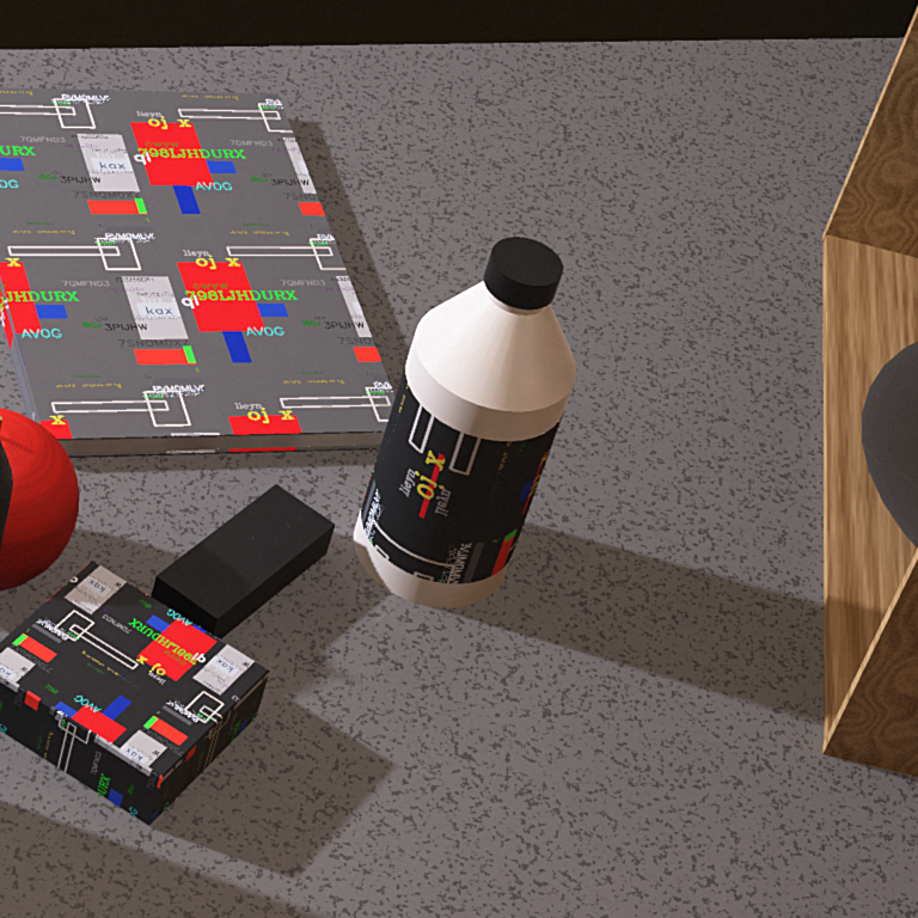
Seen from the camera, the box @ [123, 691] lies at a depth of 1.175m.
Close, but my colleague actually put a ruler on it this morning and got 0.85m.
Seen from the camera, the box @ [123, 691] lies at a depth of 0.85m.
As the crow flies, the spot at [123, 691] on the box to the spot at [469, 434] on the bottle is 0.127m.
